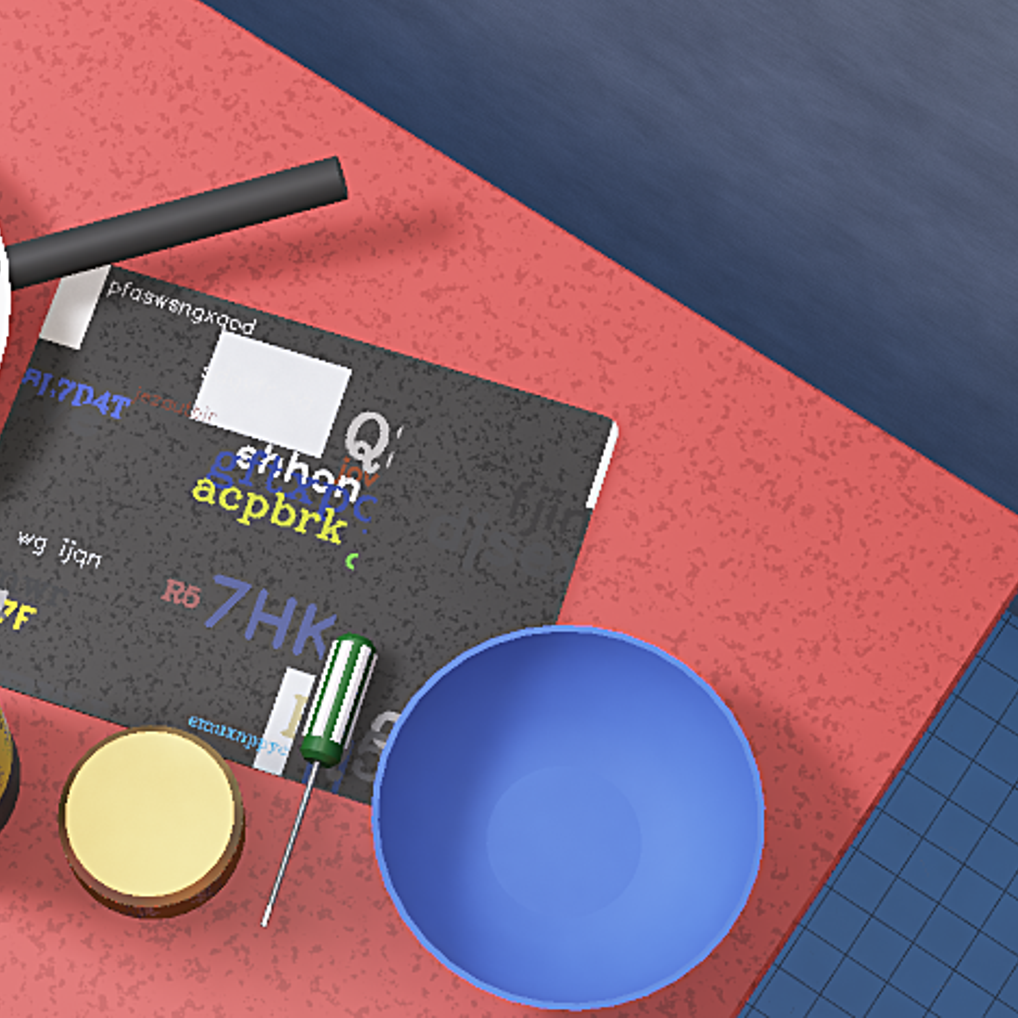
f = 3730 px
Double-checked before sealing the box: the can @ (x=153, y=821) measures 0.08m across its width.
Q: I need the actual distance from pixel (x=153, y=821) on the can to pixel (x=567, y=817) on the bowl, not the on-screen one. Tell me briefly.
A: 0.18m
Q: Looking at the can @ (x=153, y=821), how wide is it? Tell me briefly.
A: 0.08m wide.
